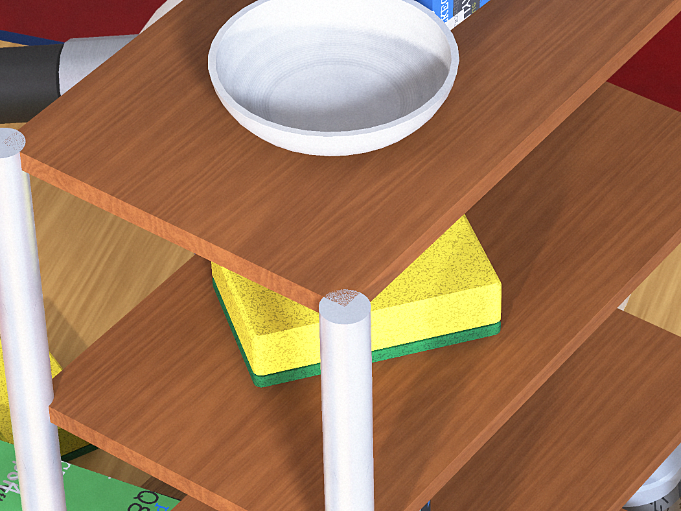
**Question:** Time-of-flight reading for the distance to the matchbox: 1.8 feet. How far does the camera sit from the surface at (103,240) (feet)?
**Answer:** Around 6.6 feet

